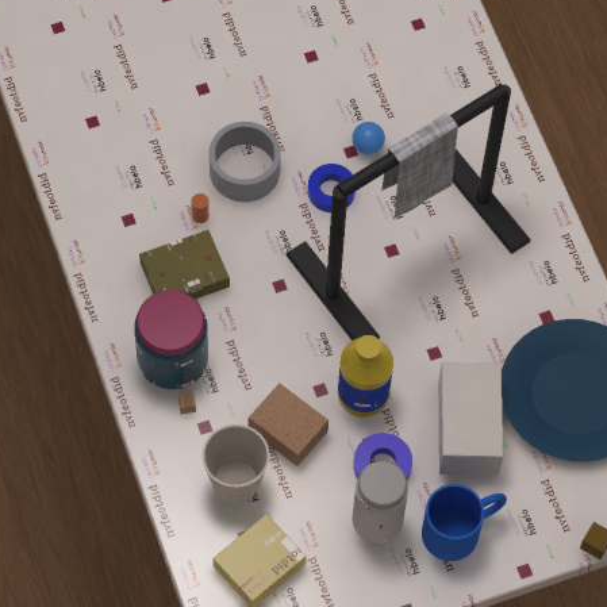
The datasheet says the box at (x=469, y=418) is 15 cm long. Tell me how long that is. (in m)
0.15 m
